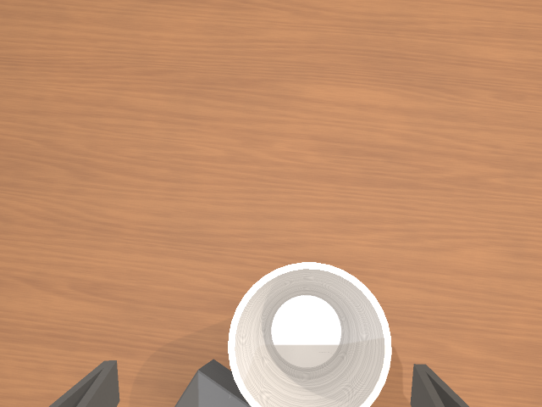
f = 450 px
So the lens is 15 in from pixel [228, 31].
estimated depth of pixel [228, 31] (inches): 15
